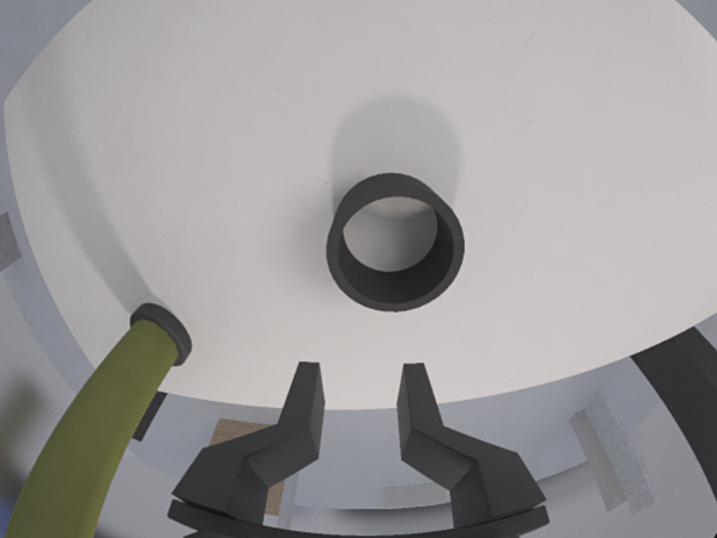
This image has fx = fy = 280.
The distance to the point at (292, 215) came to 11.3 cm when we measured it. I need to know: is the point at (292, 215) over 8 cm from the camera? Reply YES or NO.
YES.
